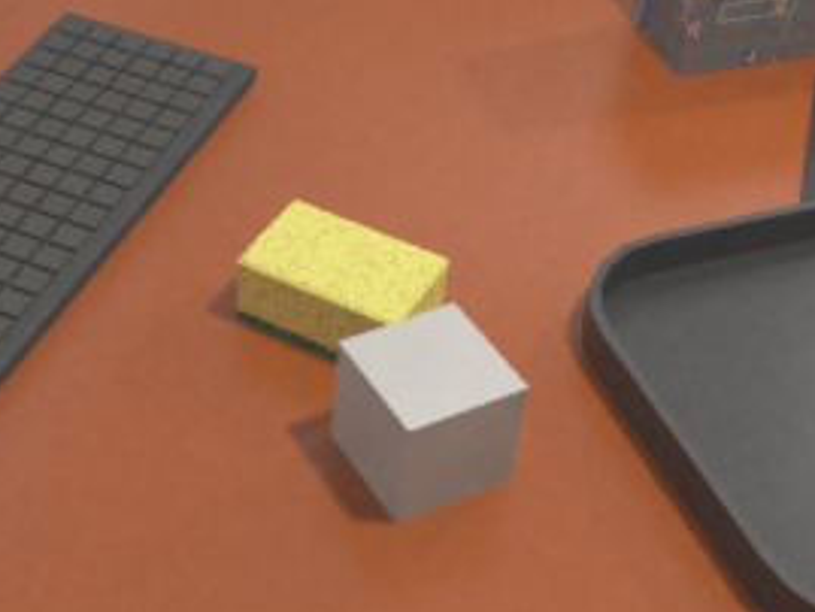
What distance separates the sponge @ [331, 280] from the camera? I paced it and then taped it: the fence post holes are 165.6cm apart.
79.9cm
